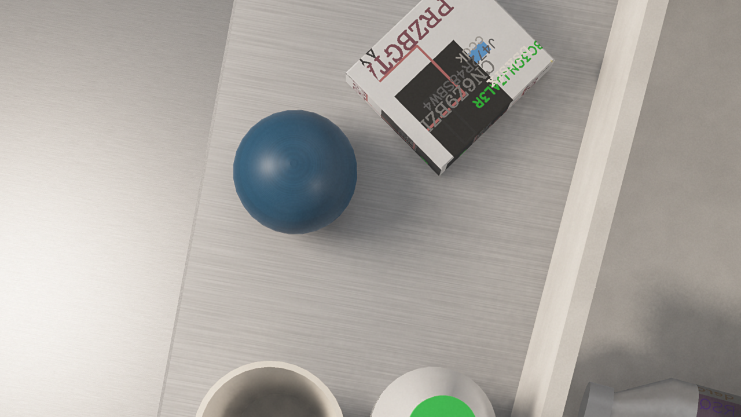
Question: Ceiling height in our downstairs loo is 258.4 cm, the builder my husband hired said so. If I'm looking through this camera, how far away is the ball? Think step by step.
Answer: Actual size ≈ 6.5 cm
Edge pixels: (233, 172), (356, 172)
Apparent size = 356 − 233 = 123 px
Focal length ≈ 1870 px
Depth = focal length × actual size / apparent size = 1870 × 6.5 / 123 = 98.8 cm
